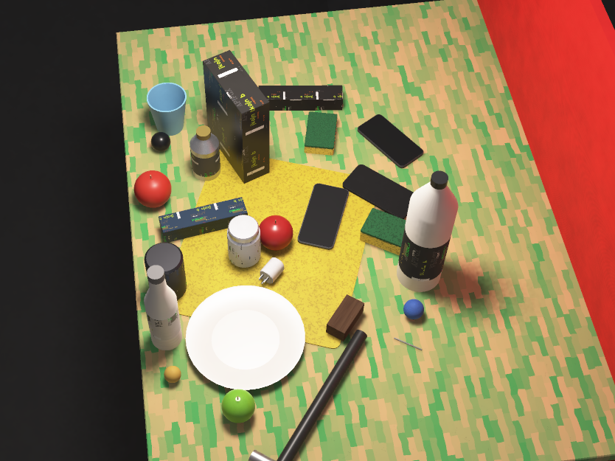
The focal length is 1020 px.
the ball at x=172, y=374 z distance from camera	1.89 m.
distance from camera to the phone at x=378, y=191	2.14 m.
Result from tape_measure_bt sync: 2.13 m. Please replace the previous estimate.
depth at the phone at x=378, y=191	2.13 m.
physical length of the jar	0.11 m.
